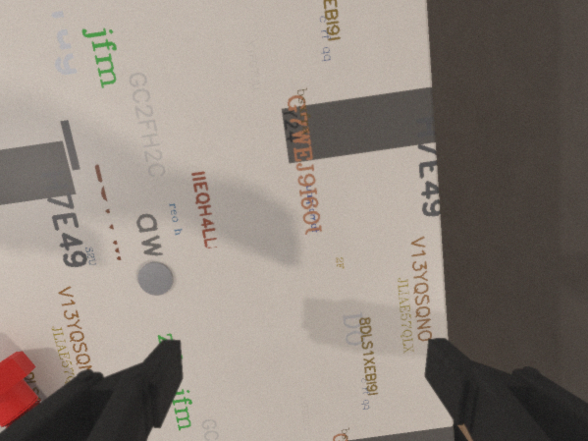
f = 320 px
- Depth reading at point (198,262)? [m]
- approx. 0.18 m
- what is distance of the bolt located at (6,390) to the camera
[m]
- approx. 0.17 m
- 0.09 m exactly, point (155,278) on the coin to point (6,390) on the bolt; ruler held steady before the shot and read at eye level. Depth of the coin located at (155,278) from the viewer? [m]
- approx. 0.17 m
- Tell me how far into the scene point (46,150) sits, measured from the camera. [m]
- approx. 0.16 m
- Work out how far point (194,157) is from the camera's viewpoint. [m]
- approx. 0.17 m
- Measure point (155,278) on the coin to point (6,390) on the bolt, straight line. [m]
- 0.09 m
